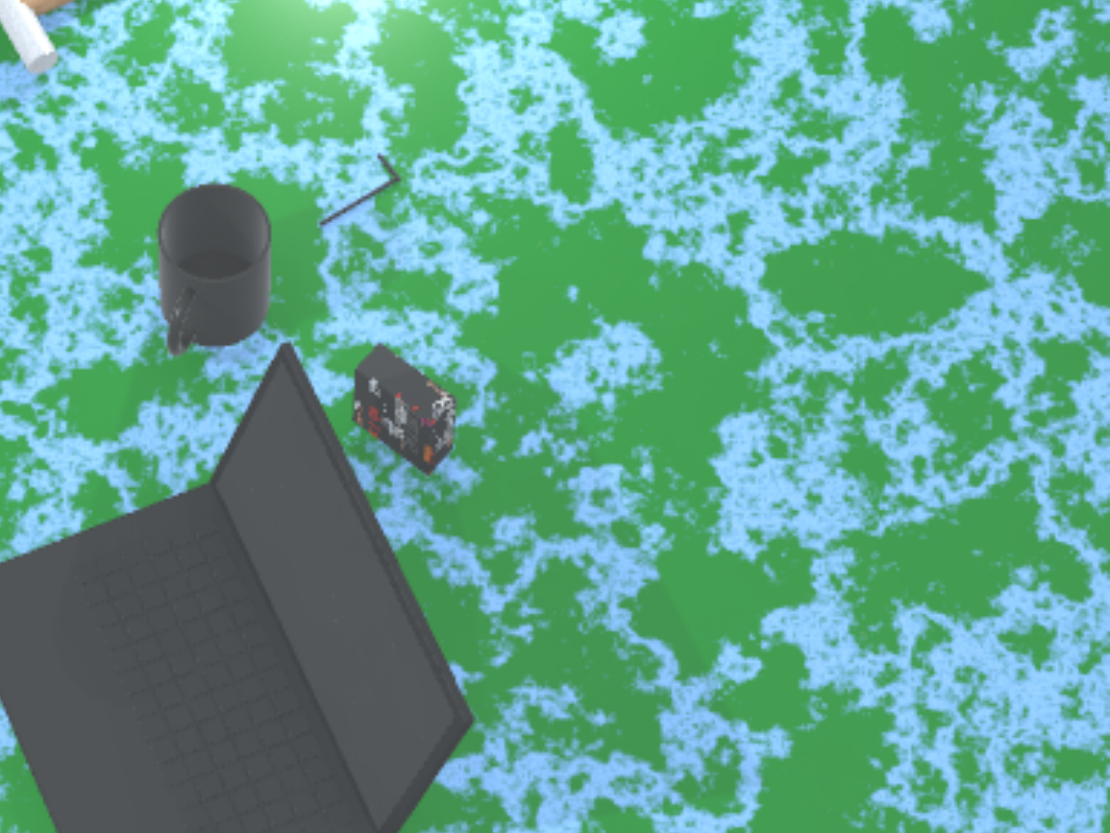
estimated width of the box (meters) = 0.09
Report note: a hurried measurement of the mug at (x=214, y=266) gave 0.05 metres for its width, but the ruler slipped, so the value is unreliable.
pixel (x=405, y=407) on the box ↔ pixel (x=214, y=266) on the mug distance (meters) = 0.23
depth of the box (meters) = 3.07
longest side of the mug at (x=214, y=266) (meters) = 0.12
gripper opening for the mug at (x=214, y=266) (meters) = 0.08
